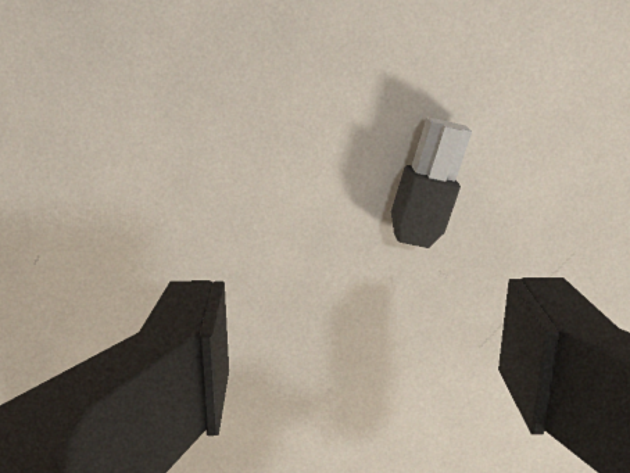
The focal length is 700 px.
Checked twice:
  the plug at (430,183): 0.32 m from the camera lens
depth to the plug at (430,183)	0.32 m
